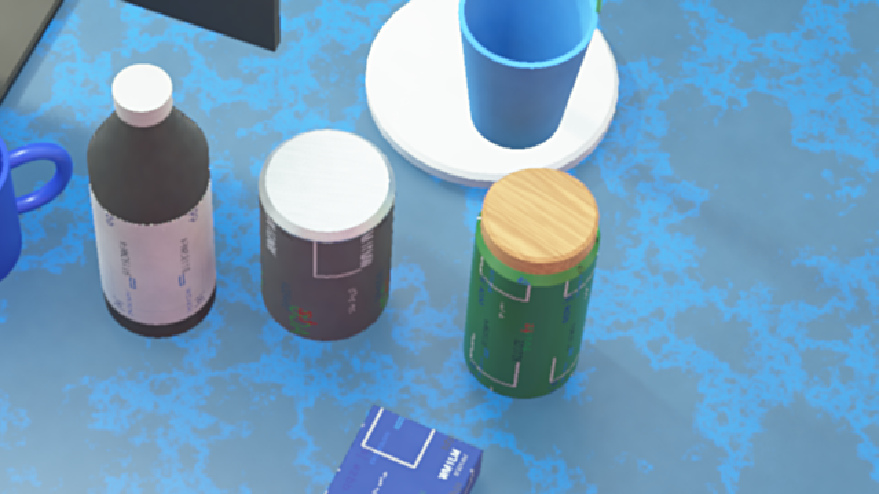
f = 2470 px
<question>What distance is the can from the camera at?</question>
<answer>1.31 m</answer>
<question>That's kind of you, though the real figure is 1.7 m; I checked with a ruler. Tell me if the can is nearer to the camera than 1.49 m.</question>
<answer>No</answer>
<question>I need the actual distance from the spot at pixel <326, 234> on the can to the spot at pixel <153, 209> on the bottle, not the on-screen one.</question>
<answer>0.12 m</answer>
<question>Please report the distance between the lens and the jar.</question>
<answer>1.66 m</answer>
